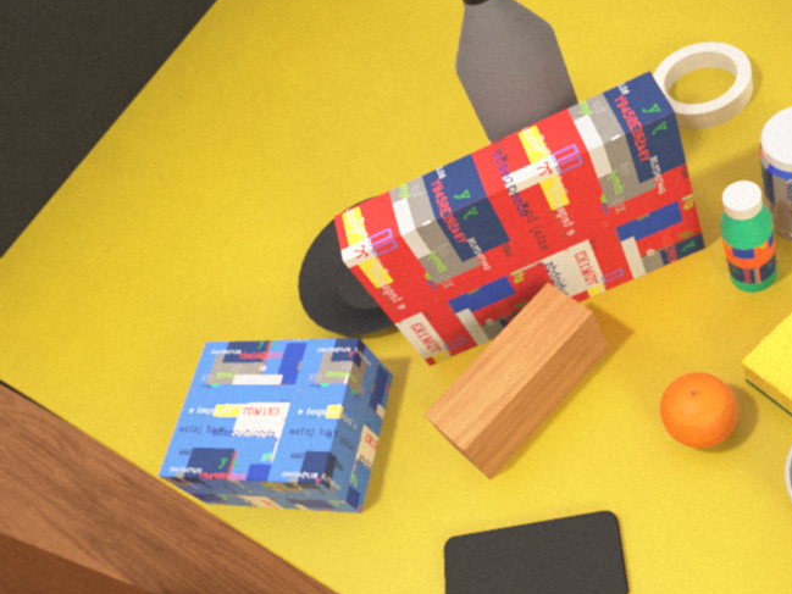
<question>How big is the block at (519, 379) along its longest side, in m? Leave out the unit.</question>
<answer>0.166</answer>
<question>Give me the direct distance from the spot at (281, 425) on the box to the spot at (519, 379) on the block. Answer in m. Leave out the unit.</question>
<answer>0.226</answer>
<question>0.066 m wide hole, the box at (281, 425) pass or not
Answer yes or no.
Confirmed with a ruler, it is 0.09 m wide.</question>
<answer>no</answer>
